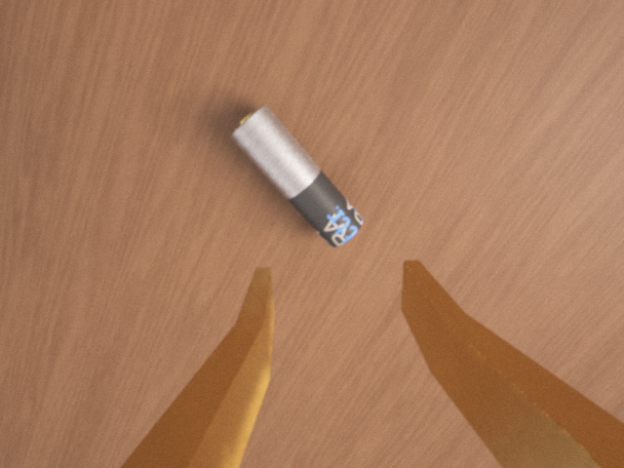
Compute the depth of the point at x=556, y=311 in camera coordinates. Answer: 22.6 cm
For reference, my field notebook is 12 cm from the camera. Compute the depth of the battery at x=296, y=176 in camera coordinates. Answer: 17.1 cm
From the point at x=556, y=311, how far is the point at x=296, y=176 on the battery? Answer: 16.9 cm
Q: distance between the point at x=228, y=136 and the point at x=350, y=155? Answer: 5.8 cm
